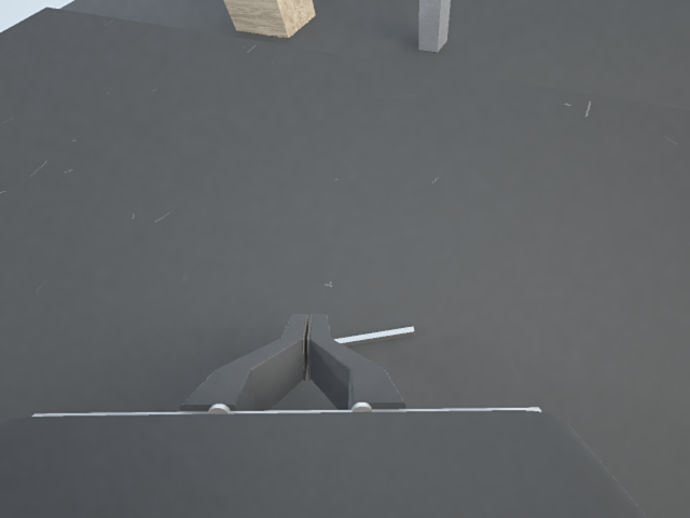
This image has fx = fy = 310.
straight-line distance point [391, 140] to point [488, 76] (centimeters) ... 133.7
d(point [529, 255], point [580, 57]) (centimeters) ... 154.5
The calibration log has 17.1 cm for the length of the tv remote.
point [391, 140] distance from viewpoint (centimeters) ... 23.3
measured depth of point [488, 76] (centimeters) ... 125.9
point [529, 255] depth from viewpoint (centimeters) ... 16.6
